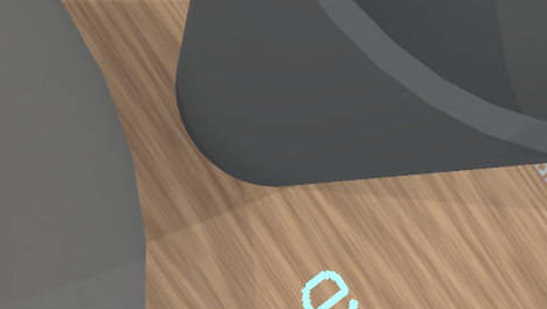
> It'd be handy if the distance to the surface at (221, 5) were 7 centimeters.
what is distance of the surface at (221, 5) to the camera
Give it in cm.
8
